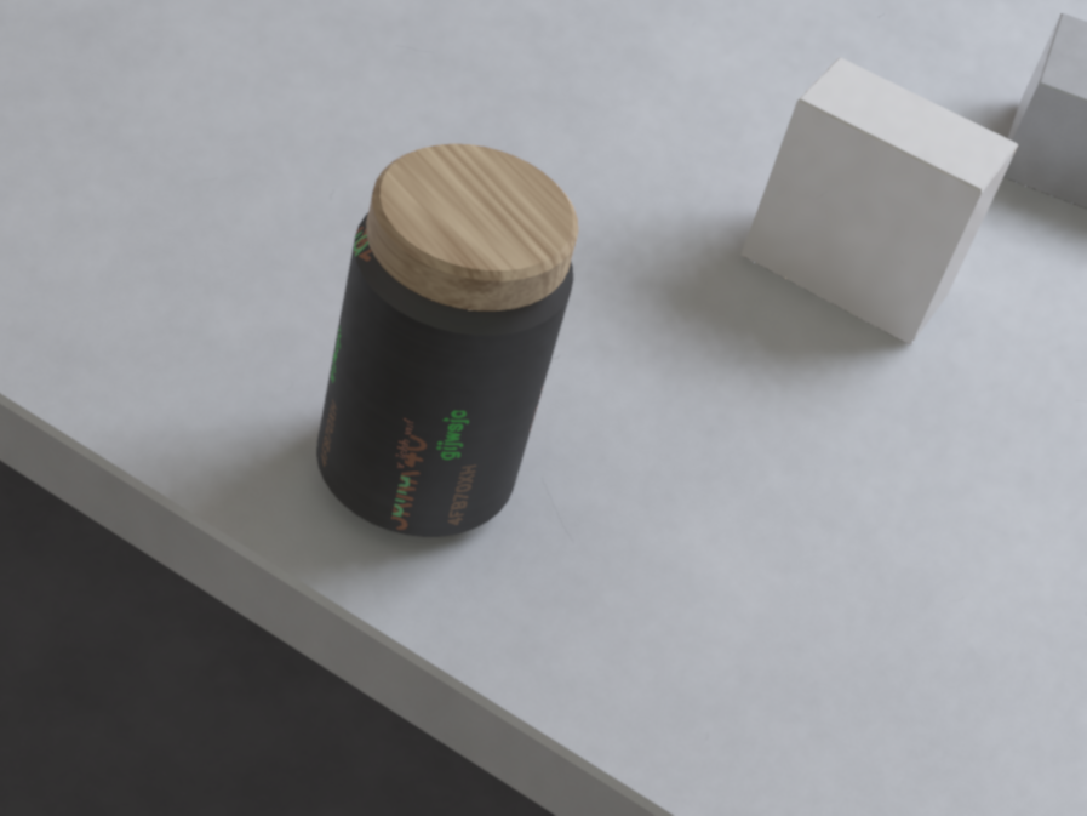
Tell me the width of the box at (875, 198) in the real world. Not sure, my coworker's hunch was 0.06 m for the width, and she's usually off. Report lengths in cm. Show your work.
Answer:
Depth ≈ 69.2 cm
Endpoints: (778, 153), (968, 246)
Size in pixels = √((968 - 778)² + (246 - 153)²) = 212 px
Focal length ≈ 1930 px
Actual size = depth · size in pixels / focal length = 69.2 · 212 / 1930 = 7.6 cm
